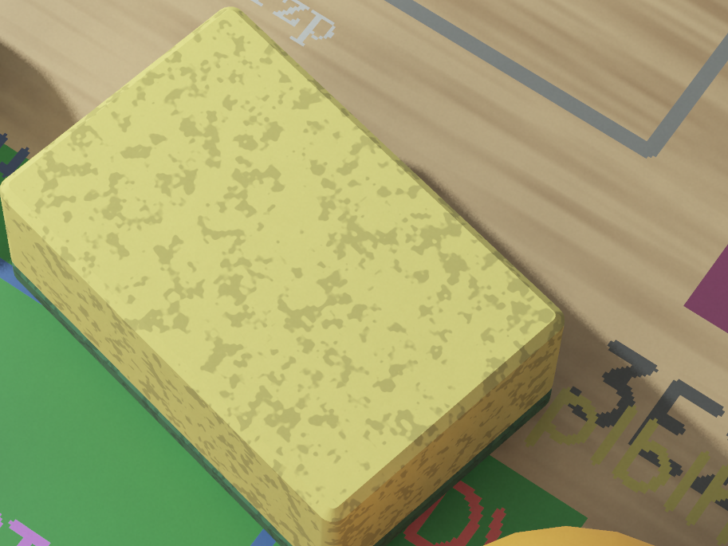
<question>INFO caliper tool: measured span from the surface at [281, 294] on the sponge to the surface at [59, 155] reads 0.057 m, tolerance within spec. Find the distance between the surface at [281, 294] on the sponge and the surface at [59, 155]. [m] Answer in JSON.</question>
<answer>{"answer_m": 0.057}</answer>
